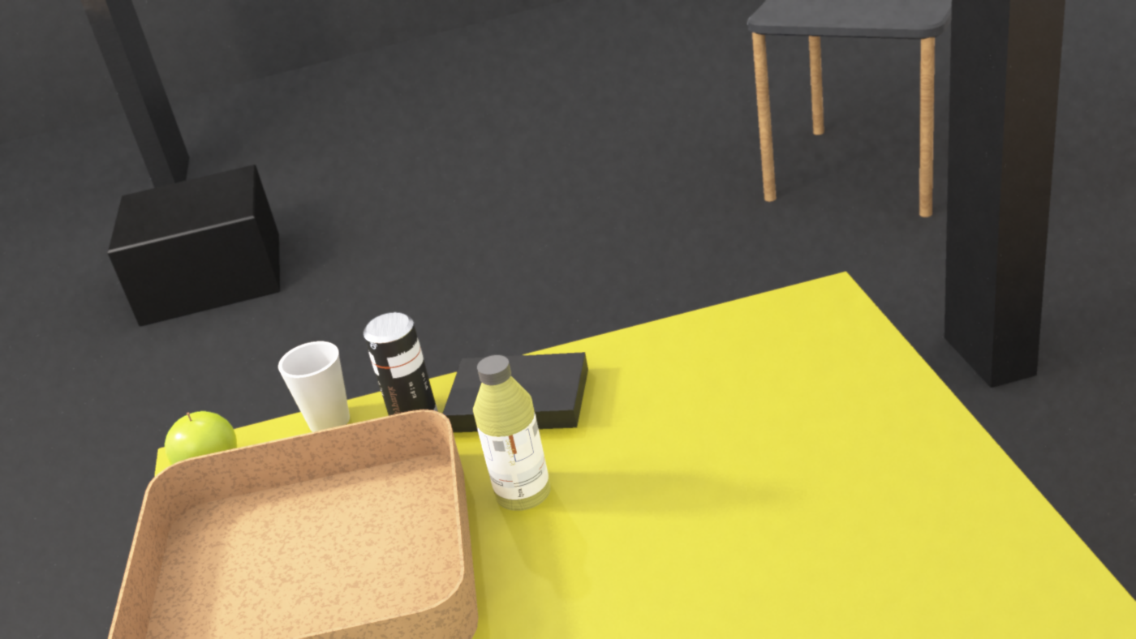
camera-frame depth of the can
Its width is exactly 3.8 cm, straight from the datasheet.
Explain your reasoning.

True span ≈ 3.8 cm (from the question)
Edges: (375, 372), (422, 359)
Apparent span = sqrt((422 - 375)^2 + (372 - 359)^2) = 49 px
Focal length ≈ 1170 px
Distance from the camera = focal length * true span / apparent span = 1170 * 3.8 / 49 = 90.7 cm
